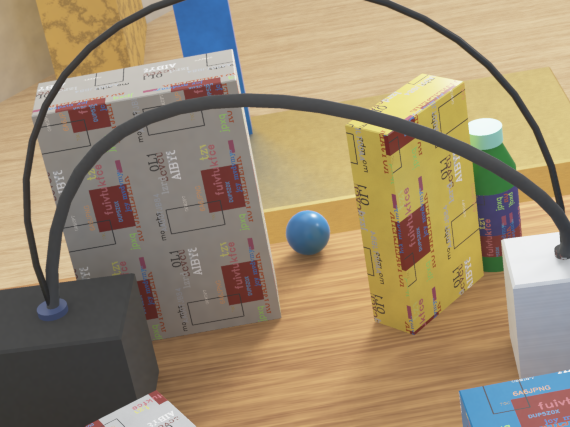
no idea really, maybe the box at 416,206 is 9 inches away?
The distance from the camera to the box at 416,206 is 40 inches.
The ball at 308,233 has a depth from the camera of 46 inches.
